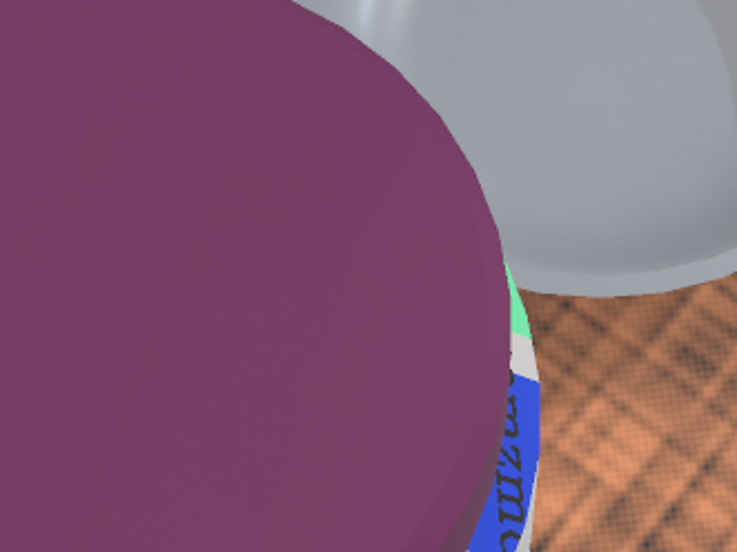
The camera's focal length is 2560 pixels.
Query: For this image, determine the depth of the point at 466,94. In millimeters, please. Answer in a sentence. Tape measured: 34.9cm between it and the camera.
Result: It's 349 millimetres away.
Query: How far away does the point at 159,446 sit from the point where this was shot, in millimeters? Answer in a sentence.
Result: It's 205 millimetres away.
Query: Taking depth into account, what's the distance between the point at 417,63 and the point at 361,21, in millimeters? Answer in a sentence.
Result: I get 10 millimetres.
